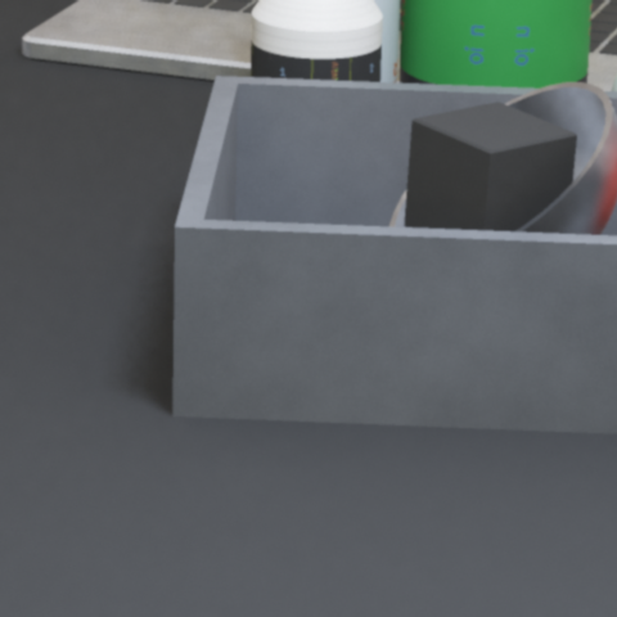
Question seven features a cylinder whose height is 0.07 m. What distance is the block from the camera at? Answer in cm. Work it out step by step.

Physical span ≈ 6.4 cm
Edge pixels: (409, 163), (573, 169)
Apparent span = sqrt((573 - 409)^2 + (169 - 163)^2) = 164 px
Focal length ≈ 3510 px
Depth = focal length * physical span / apparent span = 3510 * 6.4 / 164 = 137.0 cm
